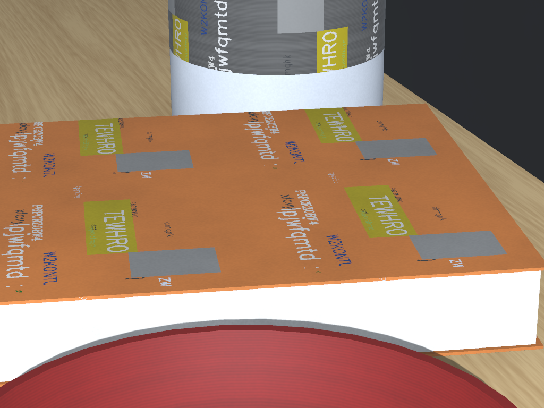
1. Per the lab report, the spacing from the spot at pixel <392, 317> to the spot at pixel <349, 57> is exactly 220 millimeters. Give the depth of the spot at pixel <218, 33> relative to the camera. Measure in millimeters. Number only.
754
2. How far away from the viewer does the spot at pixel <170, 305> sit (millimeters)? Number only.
564
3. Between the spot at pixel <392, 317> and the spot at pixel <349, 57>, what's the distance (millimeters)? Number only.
220
